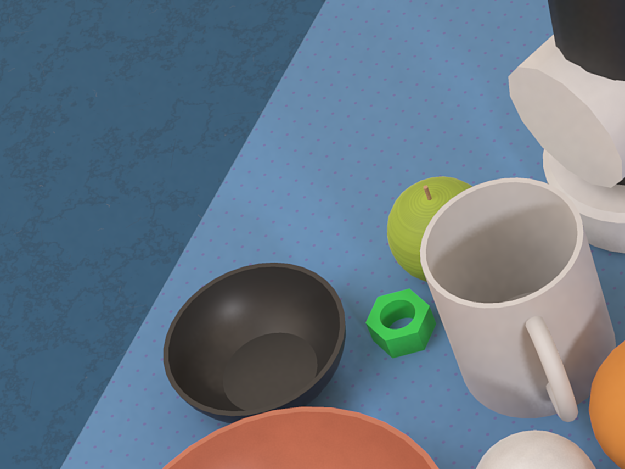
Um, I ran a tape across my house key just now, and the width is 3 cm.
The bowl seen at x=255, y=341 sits 138 cm from the camera.
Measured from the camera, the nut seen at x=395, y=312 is 136 cm away.
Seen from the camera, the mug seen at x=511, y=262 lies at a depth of 133 cm.
